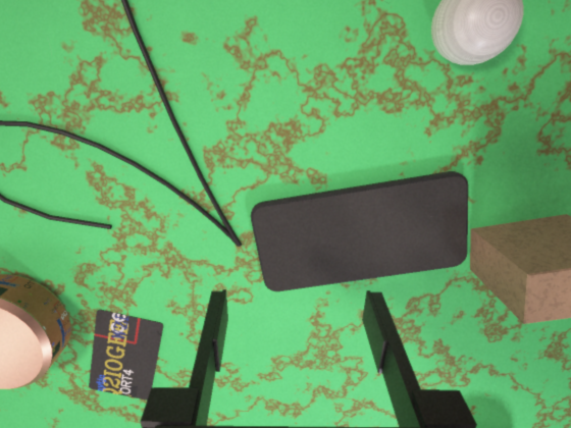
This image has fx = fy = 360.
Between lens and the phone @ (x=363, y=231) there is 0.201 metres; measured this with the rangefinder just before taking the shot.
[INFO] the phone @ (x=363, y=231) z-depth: 0.201 metres.
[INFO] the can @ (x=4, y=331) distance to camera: 0.195 metres.
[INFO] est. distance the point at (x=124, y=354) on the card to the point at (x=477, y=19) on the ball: 0.265 metres.
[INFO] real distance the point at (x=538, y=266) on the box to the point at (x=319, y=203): 0.103 metres.
